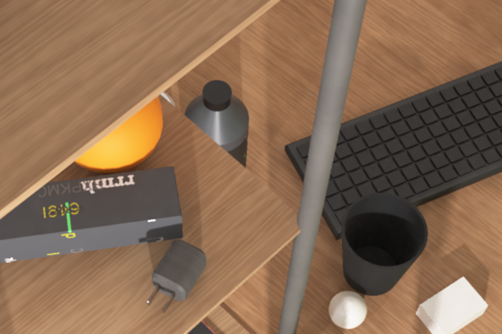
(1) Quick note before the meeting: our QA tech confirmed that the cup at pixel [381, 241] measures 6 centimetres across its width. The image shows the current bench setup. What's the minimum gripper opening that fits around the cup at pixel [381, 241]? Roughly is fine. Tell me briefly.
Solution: 6 centimetres wide.
